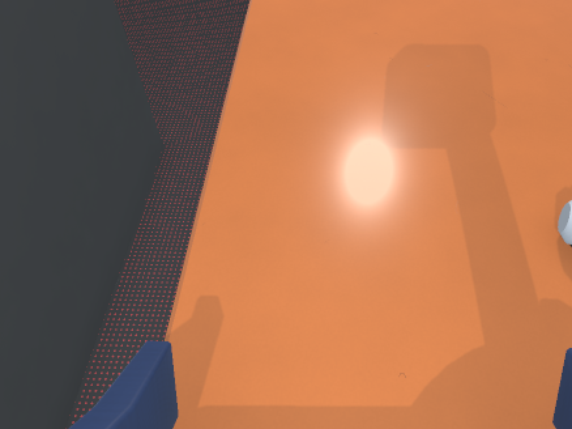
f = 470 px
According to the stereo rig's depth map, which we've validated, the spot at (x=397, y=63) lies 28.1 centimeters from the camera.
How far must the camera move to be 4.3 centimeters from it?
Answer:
23.8 centimeters
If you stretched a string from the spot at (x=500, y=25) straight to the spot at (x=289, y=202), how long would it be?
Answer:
20.5 centimeters
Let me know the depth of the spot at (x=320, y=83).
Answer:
27.2 centimeters
